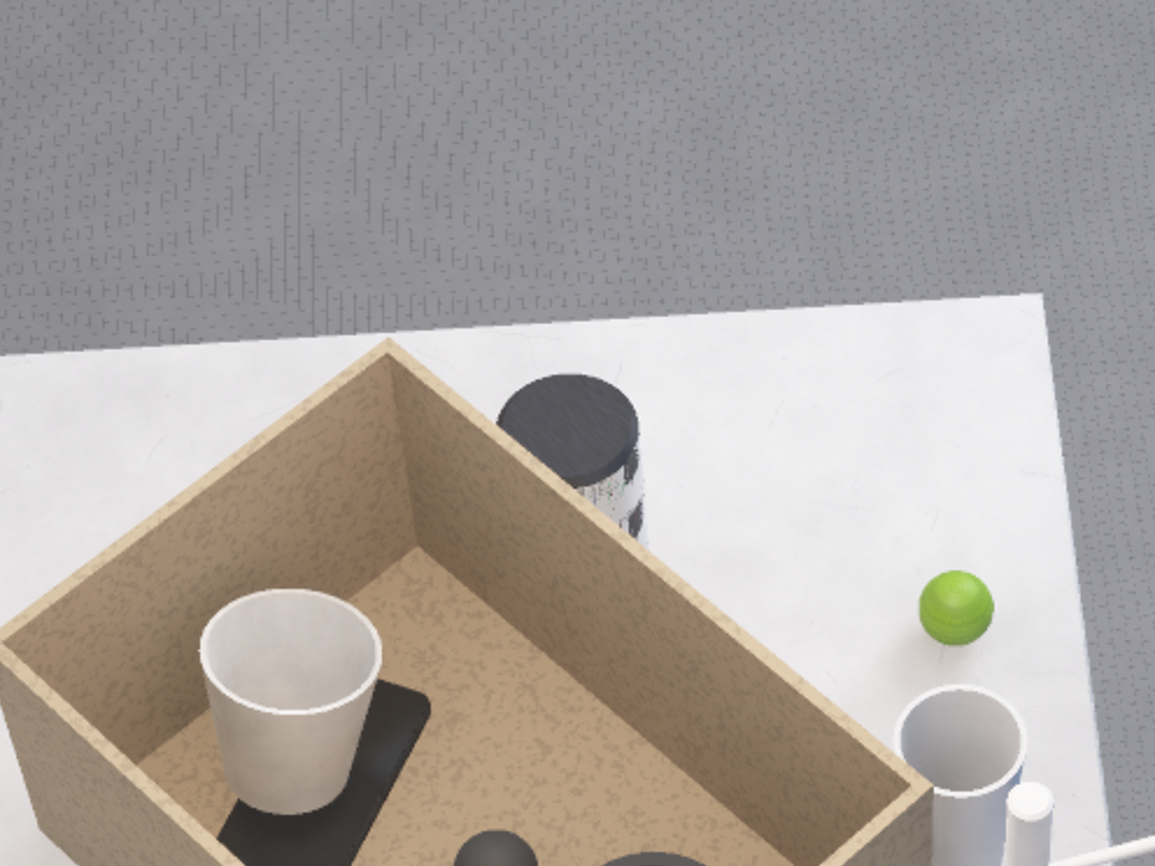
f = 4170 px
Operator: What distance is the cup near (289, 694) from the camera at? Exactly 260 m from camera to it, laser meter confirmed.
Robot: 260 m can't be right. It looks like about 2.13 m.
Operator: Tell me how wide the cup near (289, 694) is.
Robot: About 0.08 m.
